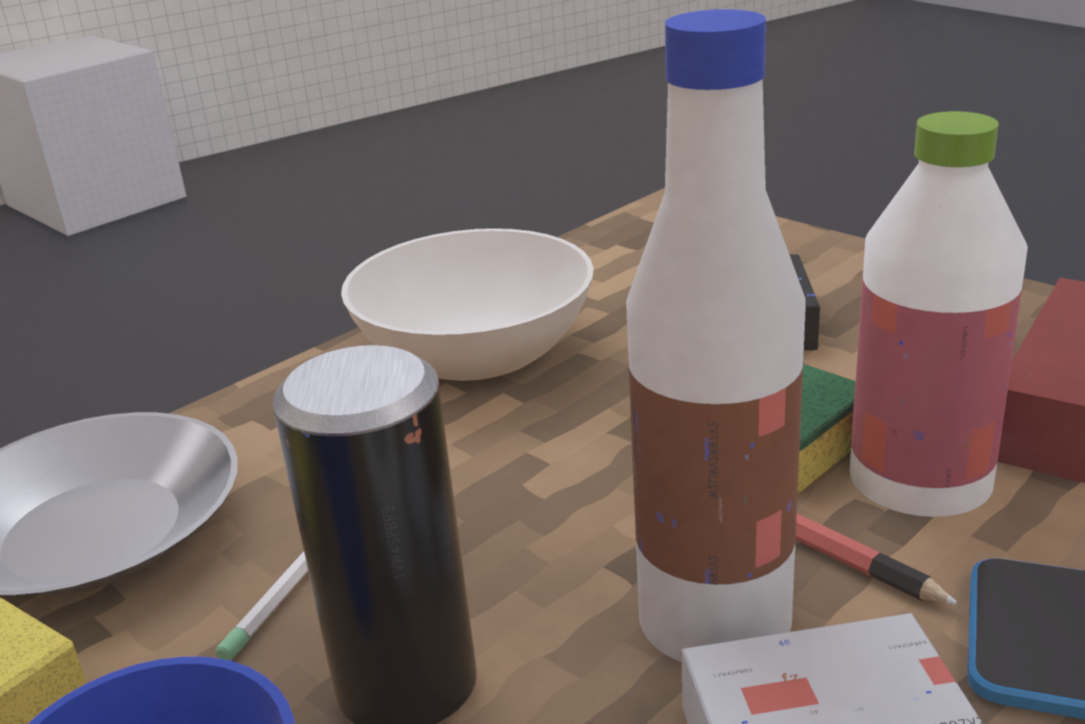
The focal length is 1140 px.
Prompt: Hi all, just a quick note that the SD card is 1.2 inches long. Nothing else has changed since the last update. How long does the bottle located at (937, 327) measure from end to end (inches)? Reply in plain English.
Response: I make the bottle located at (937, 327) about 6.8 inches.

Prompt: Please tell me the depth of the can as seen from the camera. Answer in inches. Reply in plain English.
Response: Depth: 14.2 inches.

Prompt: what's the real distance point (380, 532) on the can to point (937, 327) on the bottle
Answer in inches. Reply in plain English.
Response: About 9.4 inches.

